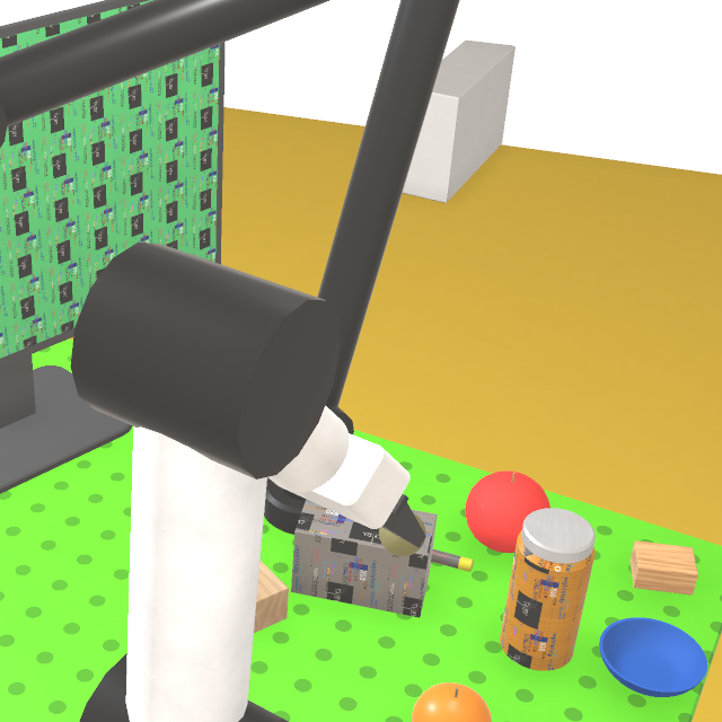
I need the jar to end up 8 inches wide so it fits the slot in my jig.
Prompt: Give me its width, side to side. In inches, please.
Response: 2.5 inches.

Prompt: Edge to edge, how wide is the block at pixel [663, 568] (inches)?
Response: 2.4 inches.

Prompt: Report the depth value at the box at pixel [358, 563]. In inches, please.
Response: 49.4 inches.

